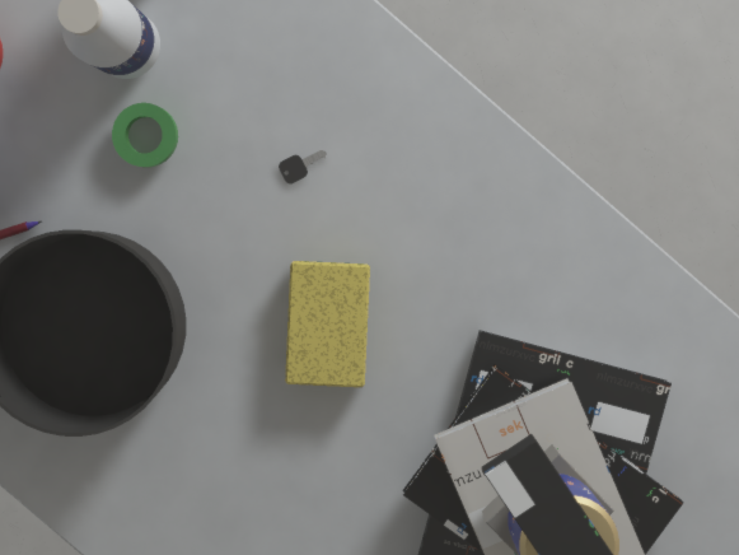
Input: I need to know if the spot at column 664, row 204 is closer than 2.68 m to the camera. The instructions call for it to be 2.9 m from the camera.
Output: yes
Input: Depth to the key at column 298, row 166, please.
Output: I'd say 1.42 m.
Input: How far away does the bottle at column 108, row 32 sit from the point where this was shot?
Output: Roughly 1.24 m.
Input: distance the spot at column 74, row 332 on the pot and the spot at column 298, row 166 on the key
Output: Around 0.24 m.
